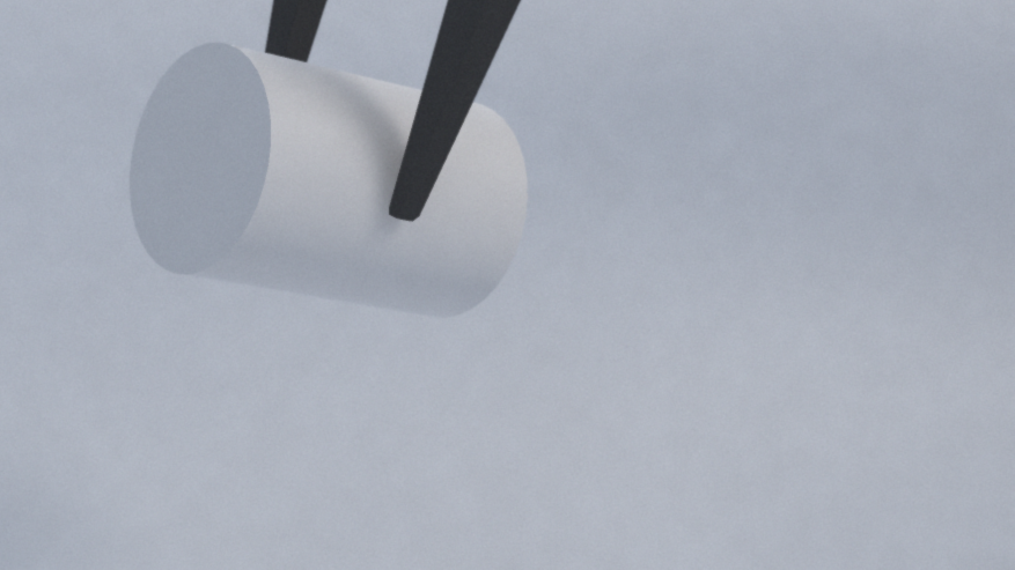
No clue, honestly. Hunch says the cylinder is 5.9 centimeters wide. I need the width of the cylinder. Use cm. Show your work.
Depth: about 53.6 cm
Endpoints: (304, 295), (353, 74)
Size in the image = sqrt((353 - 304)^2 + (295 - 74)^2) = 226 px
Focal length: about 2620 px
Actual size = depth * size in the image / focal length = 53.6 * 226 / 2620 = 4.6 cm
